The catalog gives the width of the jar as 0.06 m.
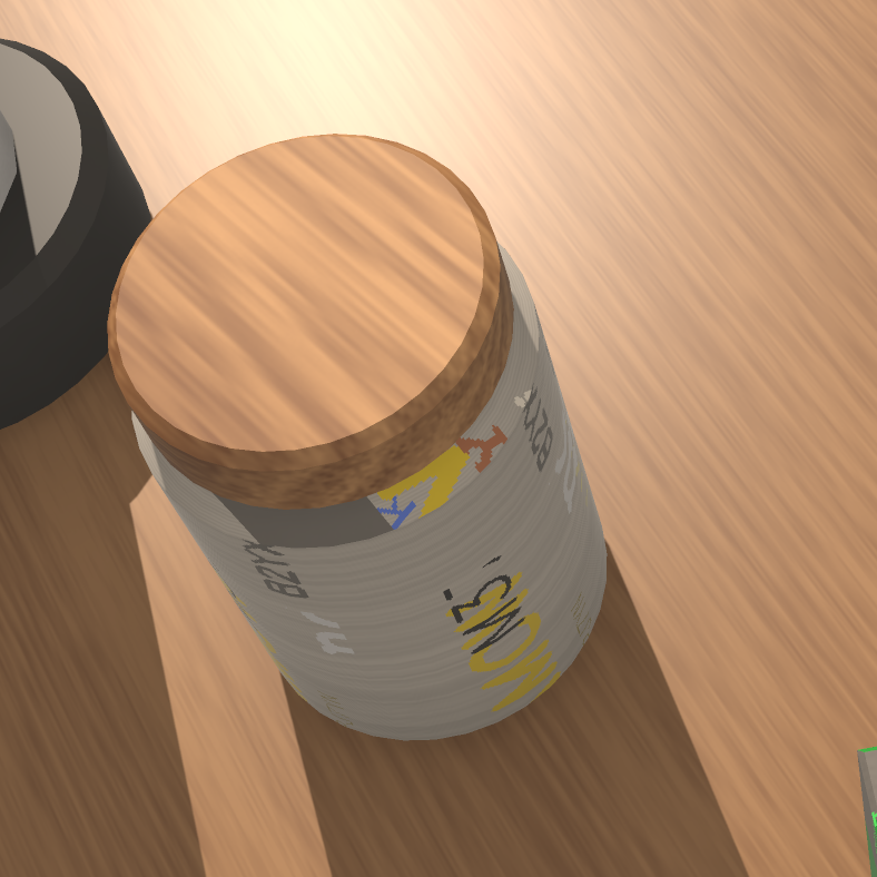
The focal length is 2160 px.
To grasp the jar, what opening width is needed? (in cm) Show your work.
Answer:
Physical size = 6.0 cm (your figure)
So the width is 6.0 cm.
